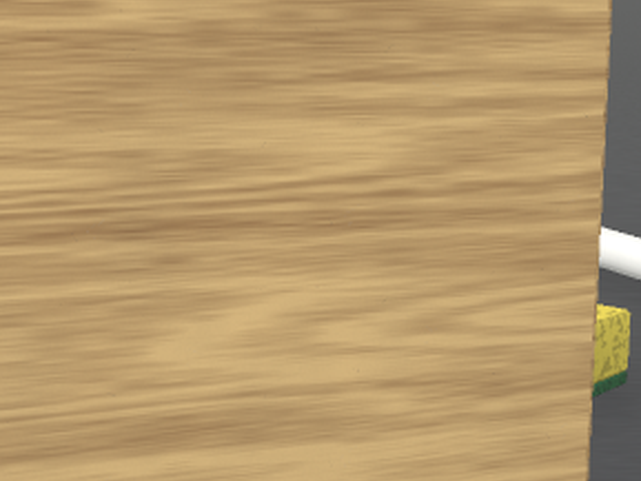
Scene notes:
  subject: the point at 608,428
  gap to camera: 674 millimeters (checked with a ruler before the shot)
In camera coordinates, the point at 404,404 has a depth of 462 millimeters.
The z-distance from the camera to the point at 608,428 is 674 millimeters.
